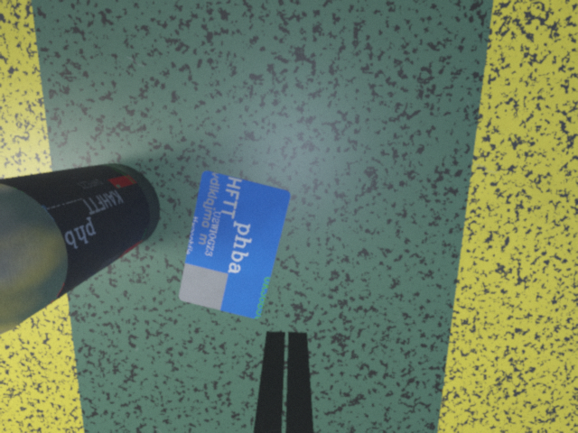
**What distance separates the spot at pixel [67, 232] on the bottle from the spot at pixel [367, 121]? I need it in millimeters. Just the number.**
157

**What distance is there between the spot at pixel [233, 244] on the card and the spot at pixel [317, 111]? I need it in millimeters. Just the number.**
93

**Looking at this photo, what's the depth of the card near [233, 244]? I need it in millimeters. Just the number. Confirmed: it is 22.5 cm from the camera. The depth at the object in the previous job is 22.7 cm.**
225

